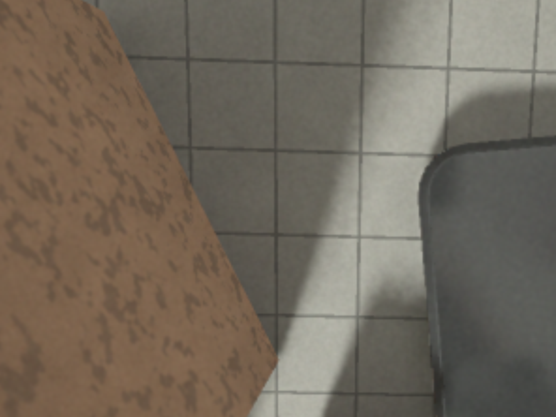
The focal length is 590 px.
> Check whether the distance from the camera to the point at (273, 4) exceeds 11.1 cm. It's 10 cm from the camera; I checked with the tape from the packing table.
Nope
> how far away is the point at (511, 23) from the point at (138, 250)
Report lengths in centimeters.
6.7
